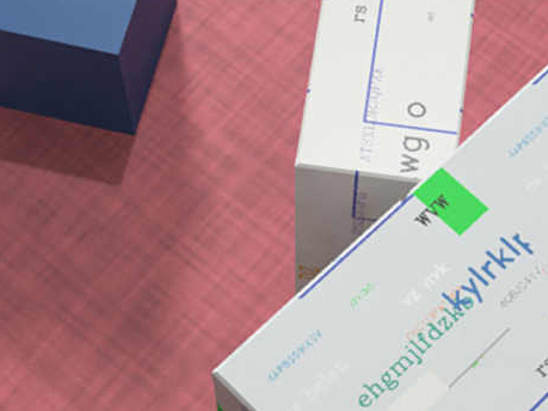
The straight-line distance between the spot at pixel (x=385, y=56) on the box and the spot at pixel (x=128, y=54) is 17 cm.
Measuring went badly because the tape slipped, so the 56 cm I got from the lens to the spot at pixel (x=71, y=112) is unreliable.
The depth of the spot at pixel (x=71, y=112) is 58 cm.
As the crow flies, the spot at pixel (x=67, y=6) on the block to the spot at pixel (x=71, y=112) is 5 cm.
